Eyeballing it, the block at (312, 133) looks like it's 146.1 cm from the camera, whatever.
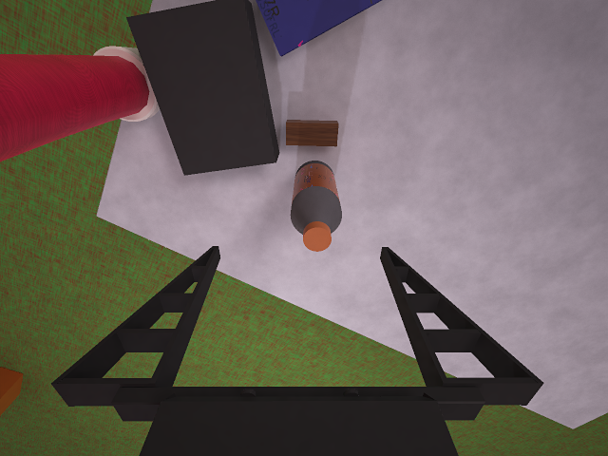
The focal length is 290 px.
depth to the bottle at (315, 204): 32.3 cm
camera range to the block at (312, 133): 40 cm
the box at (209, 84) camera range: 34.6 cm
